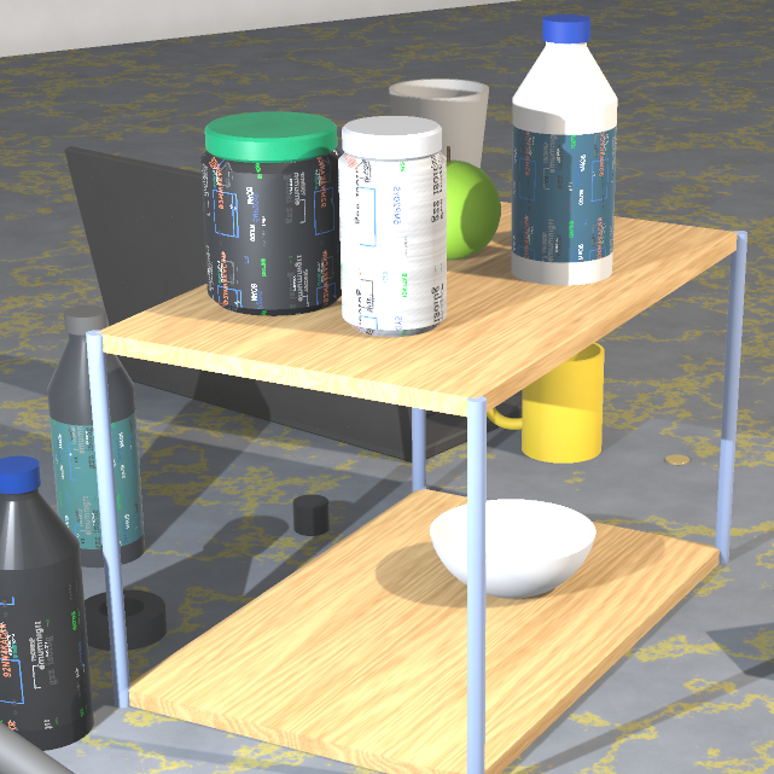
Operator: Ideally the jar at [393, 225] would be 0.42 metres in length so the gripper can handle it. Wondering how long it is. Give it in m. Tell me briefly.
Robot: The overall length of the jar at [393, 225] works out to 0.13 metres.
